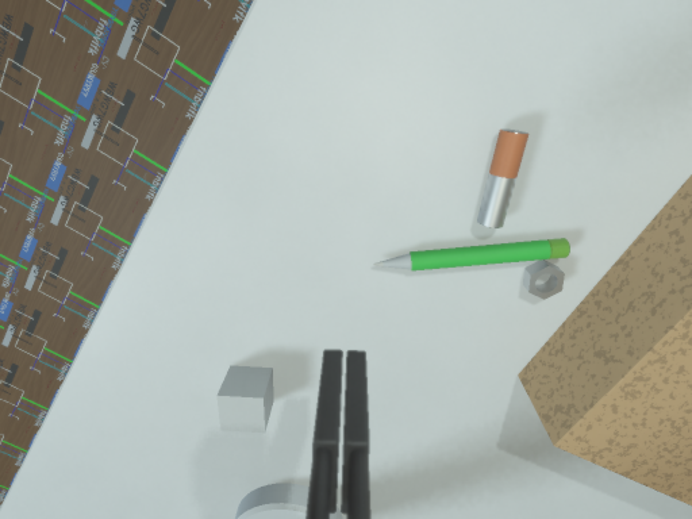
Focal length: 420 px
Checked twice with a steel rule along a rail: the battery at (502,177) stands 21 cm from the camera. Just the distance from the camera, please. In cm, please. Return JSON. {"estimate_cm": 21}
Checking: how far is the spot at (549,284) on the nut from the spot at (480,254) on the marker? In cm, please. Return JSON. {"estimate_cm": 5}
